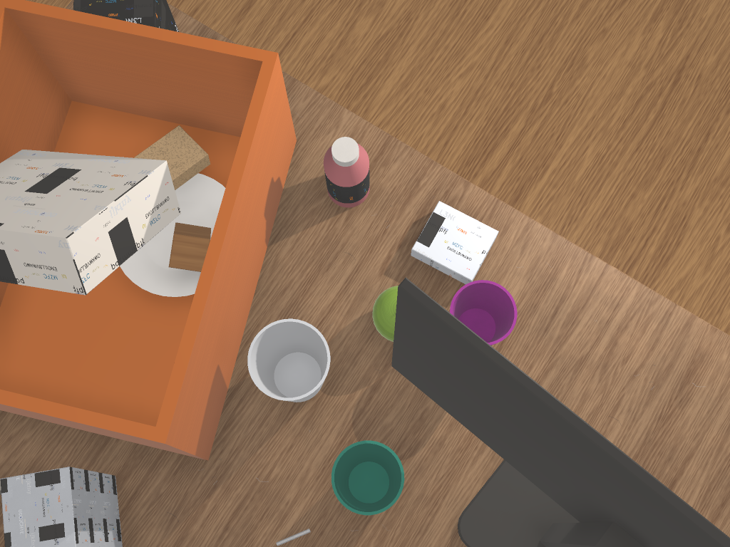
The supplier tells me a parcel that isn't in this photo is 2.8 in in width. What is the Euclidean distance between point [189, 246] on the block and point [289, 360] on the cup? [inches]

6.8 in

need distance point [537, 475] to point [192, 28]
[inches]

28.2 in

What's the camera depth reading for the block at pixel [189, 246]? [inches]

41.4 in

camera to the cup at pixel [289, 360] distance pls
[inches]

42.2 in

